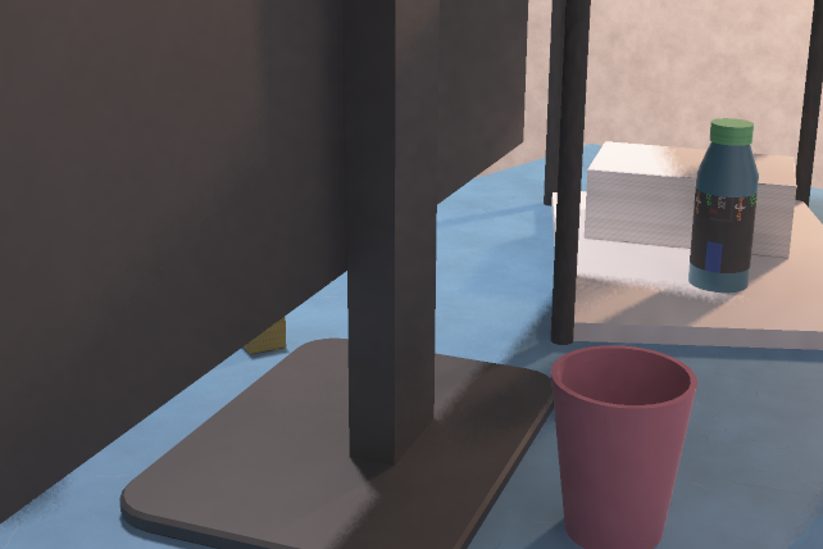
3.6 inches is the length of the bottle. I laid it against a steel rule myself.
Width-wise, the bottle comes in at 1.2 inches.
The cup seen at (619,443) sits 13.9 inches from the camera.
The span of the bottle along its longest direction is 3.6 inches.
